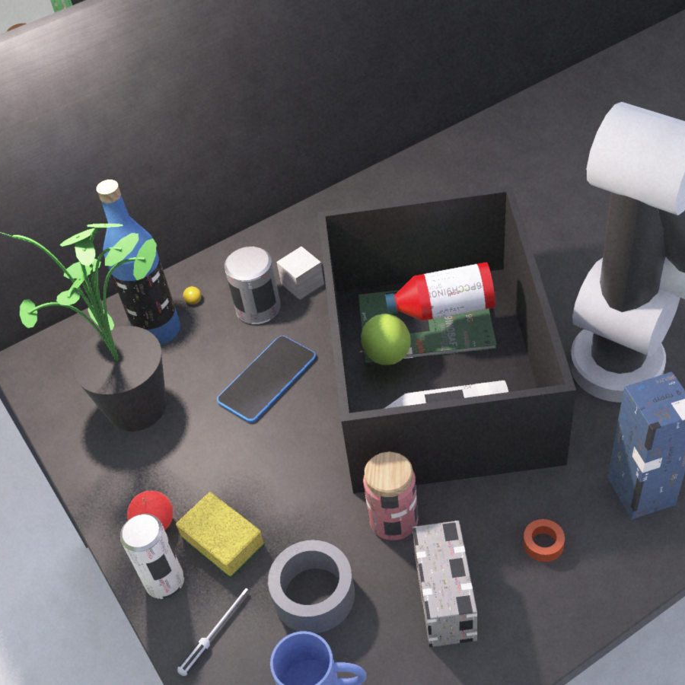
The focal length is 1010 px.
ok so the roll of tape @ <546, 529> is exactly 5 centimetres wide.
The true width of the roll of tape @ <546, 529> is 5 centimetres.
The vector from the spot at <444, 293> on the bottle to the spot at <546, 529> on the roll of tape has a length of 36 centimetres.
